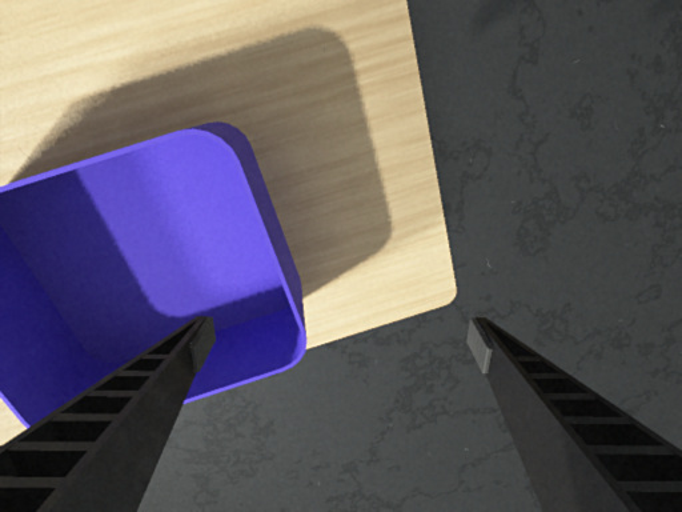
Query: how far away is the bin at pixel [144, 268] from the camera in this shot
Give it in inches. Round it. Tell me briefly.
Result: Depth: 10 in.
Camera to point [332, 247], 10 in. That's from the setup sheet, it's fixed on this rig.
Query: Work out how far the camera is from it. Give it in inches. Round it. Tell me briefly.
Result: The depth is 10 in.
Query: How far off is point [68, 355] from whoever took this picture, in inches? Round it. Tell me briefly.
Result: It's 9 in away.
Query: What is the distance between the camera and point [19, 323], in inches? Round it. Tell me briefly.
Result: That's 8 in.
